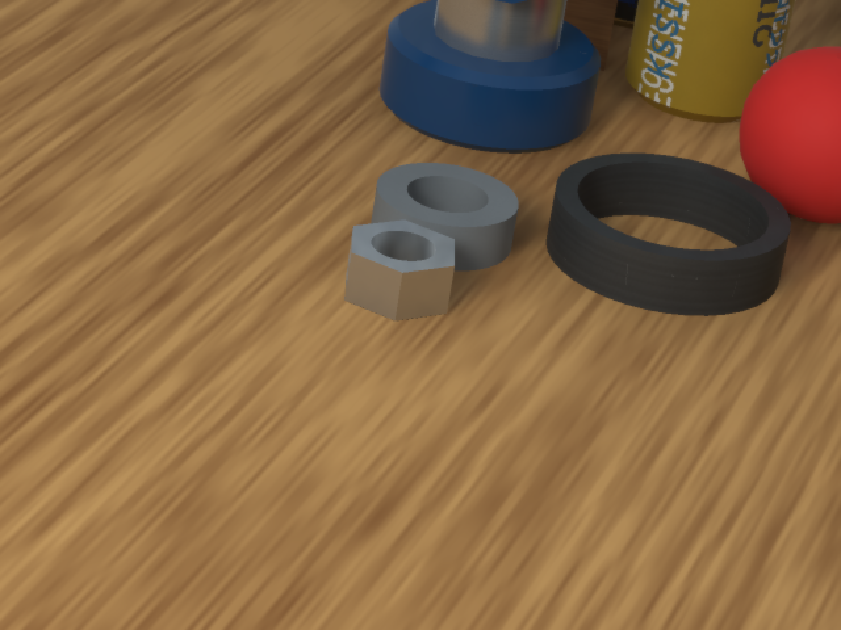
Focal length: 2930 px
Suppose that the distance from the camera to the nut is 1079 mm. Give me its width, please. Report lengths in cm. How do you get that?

Depth ≈ 107.9 cm (your figure)
Edge pixels: (349, 263), (453, 278)
Span in the image = sqrt((453 - 349)^2 + (278 - 263)^2) = 105 px
Actual span = depth * span in the image / focal length = 107.9 * 105 / 2930 = 3.9 cm
